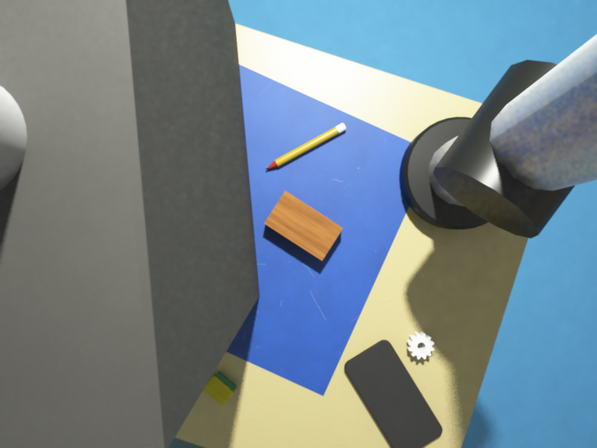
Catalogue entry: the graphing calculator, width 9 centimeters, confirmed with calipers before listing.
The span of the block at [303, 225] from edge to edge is 4.9 centimeters.
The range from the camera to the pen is 64 centimeters.
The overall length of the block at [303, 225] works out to 8.6 centimeters.
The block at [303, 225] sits 62.1 centimeters from the camera.
